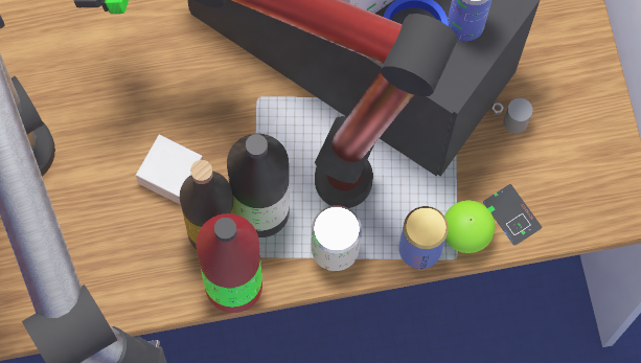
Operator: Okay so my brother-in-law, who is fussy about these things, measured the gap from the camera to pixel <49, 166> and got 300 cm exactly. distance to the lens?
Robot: No need to estimate: it's 300 cm.
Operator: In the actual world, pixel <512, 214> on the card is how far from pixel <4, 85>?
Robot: I get 104 cm.
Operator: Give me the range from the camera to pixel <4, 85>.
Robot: That's 234 cm.
